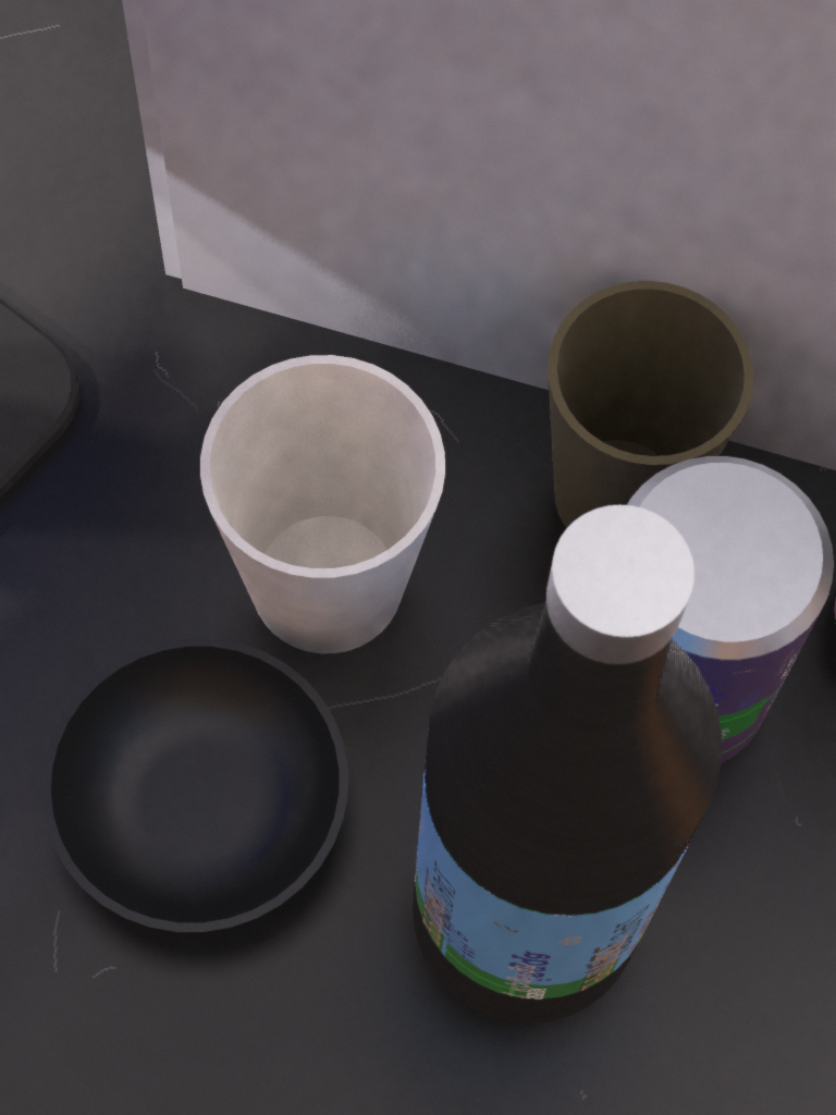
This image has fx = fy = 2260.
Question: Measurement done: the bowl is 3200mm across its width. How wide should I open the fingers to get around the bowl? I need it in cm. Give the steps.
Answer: 3200mm can't be right, so I'll go by the picture.
Depth ≈ 74.2 cm
Endpoints: (42, 785), (347, 785)
Apparent size = 347 - 42 = 305 px
True size = depth × apparent size / focal length = 74.2 × 305 / 2260 = 10.0 cm
